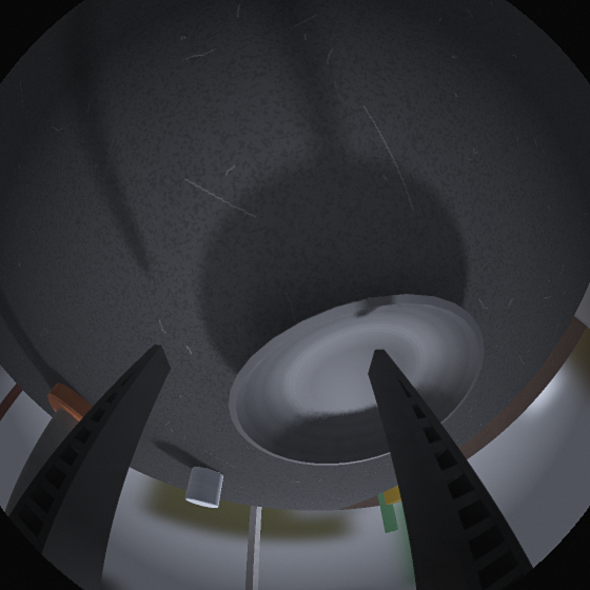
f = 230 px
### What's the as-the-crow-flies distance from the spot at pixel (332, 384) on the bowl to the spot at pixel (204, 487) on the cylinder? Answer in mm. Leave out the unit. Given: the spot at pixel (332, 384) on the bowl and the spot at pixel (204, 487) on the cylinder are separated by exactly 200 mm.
200

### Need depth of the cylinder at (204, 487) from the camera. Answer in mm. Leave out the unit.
163

